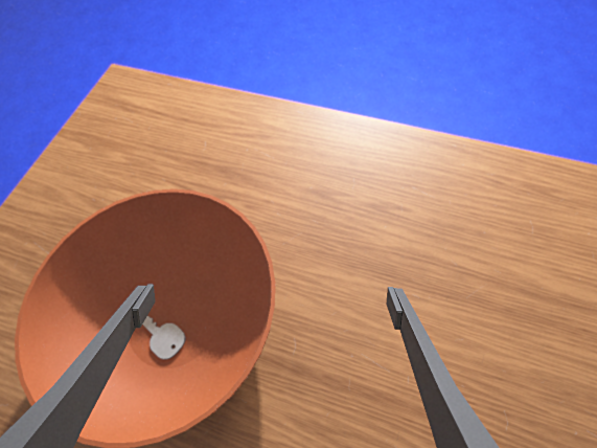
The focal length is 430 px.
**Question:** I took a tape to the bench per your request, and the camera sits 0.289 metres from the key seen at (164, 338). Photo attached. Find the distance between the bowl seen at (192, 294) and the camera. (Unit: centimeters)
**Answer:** 30.4 cm from the camera.

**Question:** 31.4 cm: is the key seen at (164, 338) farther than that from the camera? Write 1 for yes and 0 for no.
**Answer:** 0

